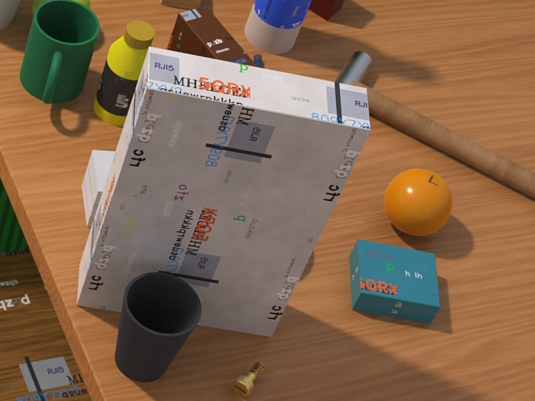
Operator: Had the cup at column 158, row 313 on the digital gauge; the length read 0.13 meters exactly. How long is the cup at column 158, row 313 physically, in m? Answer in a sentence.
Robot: It's 0.13 meters, as stated.
